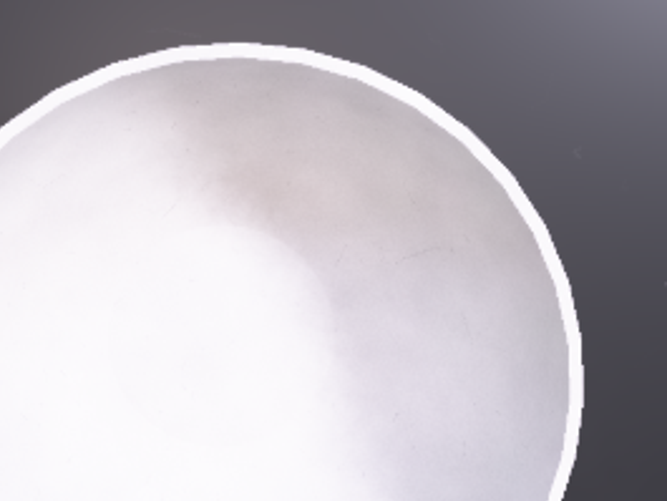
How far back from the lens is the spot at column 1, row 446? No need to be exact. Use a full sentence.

The depth of the spot at column 1, row 446 is 26 centimetres.

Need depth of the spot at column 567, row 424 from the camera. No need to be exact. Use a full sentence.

The spot at column 567, row 424 sits 24 centimetres from the camera.

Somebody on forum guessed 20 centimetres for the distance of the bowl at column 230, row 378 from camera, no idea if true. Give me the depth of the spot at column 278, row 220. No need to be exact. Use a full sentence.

The range from the camera to the spot at column 278, row 220 is 28 centimetres.

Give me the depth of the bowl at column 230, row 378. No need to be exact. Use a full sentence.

The bowl at column 230, row 378 has a depth from the camera of 29 centimetres.

